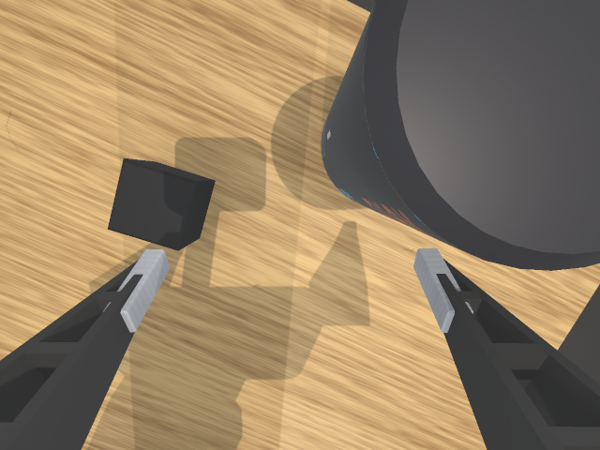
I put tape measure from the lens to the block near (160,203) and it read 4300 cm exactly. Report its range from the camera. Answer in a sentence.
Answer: I think there's been a mix-up: it looks like 13.8 cm, not 4300 cm.
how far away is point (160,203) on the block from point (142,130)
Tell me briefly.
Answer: Close to 5.4 cm.
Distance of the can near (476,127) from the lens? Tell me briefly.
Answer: Roughly 4.7 cm.
